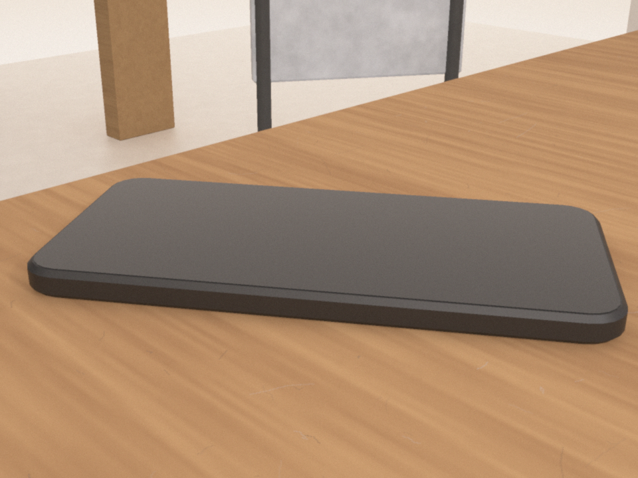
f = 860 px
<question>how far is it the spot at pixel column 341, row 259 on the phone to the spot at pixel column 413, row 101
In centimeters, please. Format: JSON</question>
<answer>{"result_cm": 20.3}</answer>
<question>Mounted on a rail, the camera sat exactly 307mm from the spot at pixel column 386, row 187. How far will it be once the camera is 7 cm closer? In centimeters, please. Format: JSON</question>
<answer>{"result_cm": 23.7}</answer>
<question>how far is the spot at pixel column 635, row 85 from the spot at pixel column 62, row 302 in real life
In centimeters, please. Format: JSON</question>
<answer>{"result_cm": 33.5}</answer>
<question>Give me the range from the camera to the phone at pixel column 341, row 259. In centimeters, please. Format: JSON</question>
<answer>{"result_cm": 23.2}</answer>
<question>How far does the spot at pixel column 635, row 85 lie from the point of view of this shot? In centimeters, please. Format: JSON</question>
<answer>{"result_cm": 44.9}</answer>
